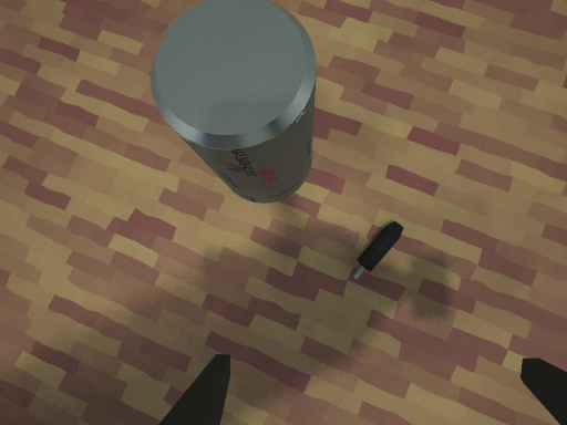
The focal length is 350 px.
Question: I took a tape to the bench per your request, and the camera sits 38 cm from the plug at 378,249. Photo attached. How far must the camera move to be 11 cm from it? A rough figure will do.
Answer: It works out to 27 cm.

